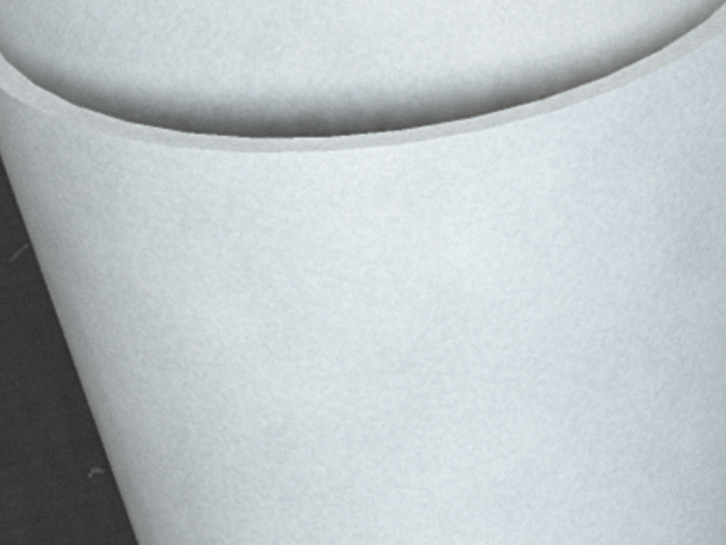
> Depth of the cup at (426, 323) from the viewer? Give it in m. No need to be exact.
0.48 m
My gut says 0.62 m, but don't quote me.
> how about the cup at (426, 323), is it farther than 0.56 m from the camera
nope
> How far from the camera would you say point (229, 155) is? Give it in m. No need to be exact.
0.47 m
